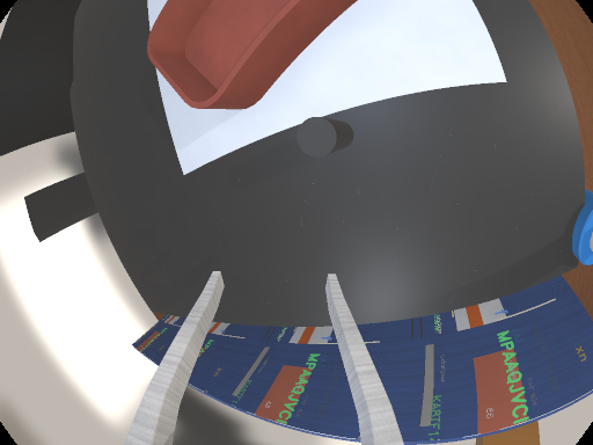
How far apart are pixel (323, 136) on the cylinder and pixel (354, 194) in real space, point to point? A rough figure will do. 10 centimeters or so.
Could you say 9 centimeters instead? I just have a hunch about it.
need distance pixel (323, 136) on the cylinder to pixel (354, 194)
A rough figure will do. I'd say 10 centimeters.
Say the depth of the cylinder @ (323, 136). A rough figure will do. Estimated at 15 centimeters.
